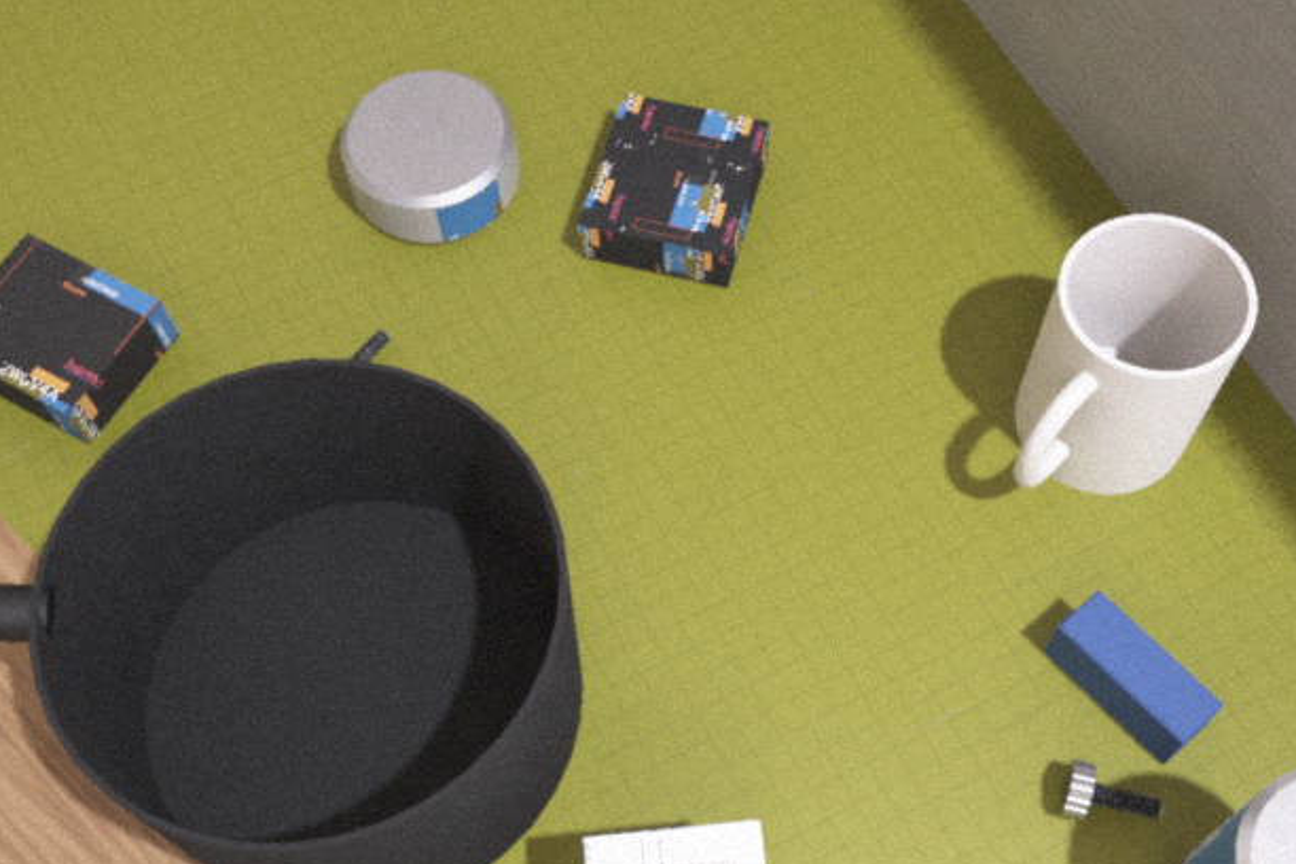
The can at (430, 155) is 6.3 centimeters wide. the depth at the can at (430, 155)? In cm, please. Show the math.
Actual size: about 6.3 cm (from the question)
Edges: (349, 182), (511, 131)
Size in pixels = sqrt((511 - 349)^2 + (182 - 131)^2) = 170 px
Focal length: about 1550 px
Depth = focal length * actual size / size in pixels = 1550 * 6.3 / 170 = 57.4 cm
